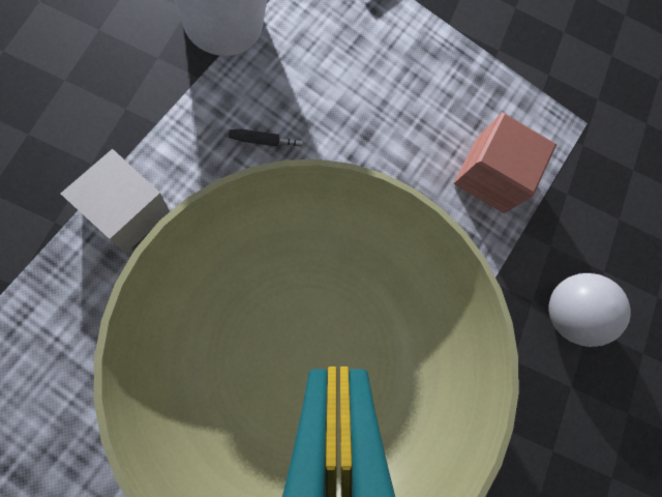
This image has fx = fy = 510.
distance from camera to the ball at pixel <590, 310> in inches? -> 10.3 inches
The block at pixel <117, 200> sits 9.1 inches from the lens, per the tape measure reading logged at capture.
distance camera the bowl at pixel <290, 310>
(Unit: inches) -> 10.2 inches
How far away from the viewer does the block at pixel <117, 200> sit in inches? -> 9.1 inches
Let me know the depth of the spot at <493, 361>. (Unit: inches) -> 9 inches
